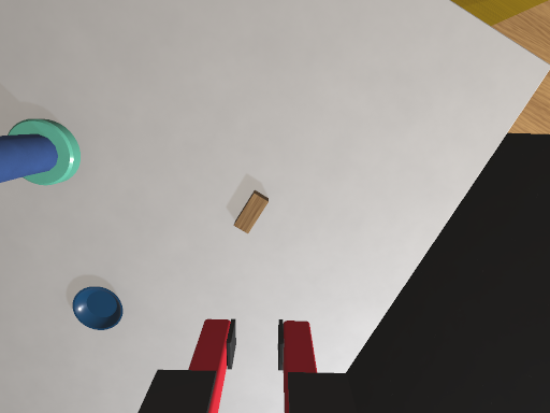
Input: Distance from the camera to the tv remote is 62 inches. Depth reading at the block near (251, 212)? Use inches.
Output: 17.4
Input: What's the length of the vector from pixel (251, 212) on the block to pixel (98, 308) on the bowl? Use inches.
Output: 11.8
